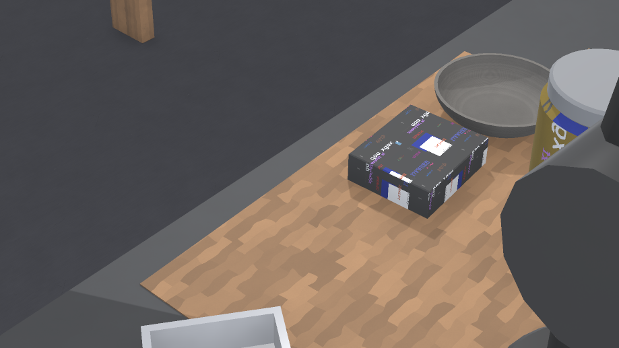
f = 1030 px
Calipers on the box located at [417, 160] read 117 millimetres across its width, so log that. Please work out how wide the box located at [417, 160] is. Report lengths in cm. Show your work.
Physical size ~ 11.7 cm (from the question)
There's nothing to calculate: the width is 11.7 cm.
